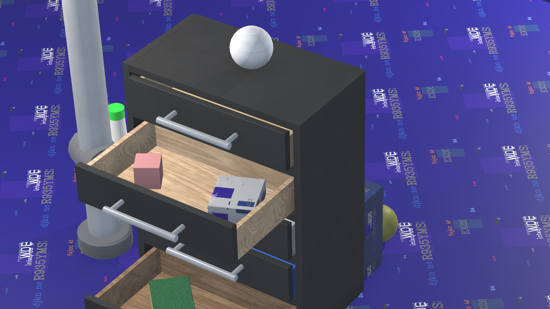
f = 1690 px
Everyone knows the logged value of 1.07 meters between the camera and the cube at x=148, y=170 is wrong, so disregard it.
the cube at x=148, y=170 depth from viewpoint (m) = 2.6
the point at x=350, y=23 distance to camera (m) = 3.56
